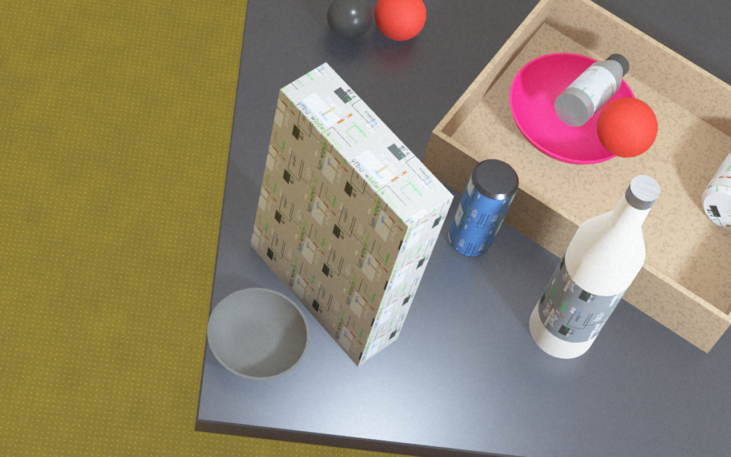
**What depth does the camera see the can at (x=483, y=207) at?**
Roughly 1.65 metres.

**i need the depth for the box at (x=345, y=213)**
1.47 metres or so.

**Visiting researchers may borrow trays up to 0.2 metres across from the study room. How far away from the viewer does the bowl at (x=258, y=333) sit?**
It's about 1.64 metres away.

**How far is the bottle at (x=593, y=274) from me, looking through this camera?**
Looks like 1.54 metres.

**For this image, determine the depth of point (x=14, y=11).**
It's roughly 2.97 metres from the lens.

